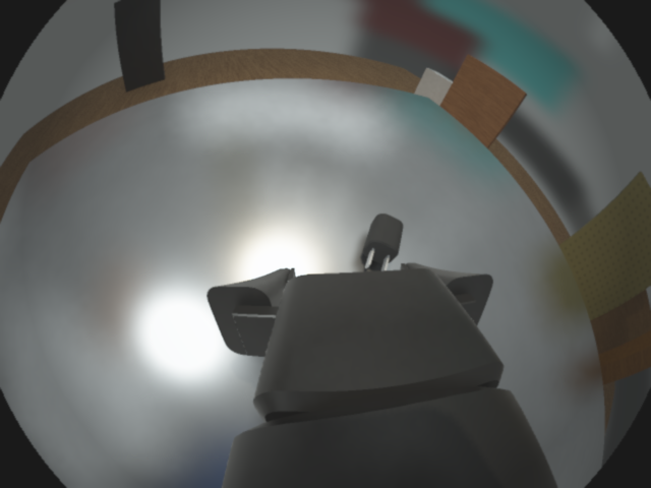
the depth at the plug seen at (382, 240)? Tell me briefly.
Looks like 153 millimeters.
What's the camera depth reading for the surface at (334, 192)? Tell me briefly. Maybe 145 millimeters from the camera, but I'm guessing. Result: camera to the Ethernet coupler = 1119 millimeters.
It's 204 millimeters away.
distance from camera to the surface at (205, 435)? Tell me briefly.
Somewhere near 84 millimeters.
